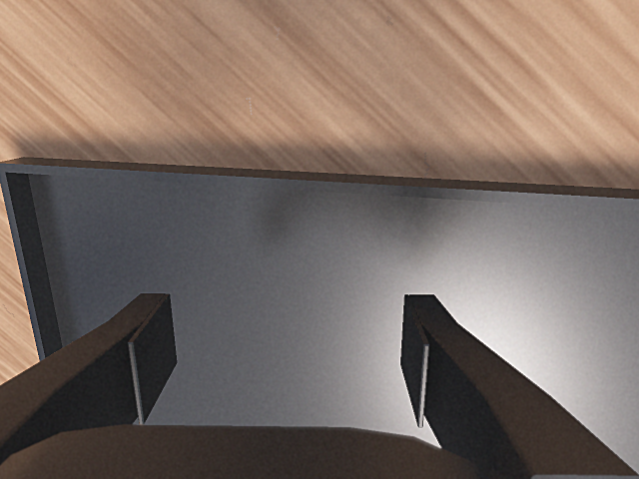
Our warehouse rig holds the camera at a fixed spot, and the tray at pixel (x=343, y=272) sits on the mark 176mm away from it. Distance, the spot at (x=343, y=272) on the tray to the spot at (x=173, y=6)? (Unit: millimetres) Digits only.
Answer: 111
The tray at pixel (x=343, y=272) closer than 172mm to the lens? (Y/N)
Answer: N.
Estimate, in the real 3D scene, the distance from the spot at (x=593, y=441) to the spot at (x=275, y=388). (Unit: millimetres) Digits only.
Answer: 144
